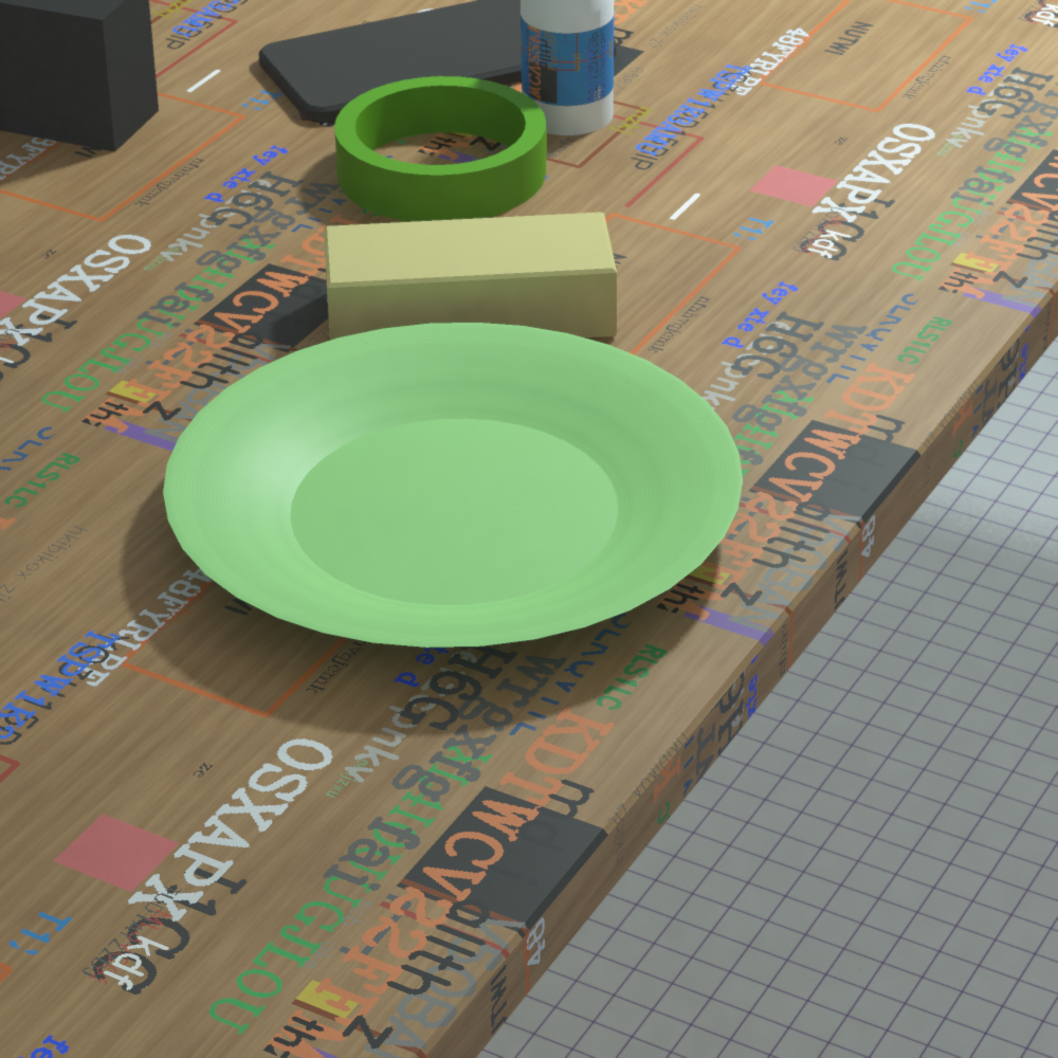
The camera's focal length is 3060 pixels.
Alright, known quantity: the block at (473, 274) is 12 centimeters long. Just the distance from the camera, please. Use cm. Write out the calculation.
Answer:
Actual size ≈ 12.0 cm (given)
Endpoints: (327, 289), (616, 274)
Size in pixels = √((616 - 327)² + (289 - 274)²) = 289 px
Depth = focal length × actual size / size in pixels = 3060 × 12.0 / 289 = 127.1 cm
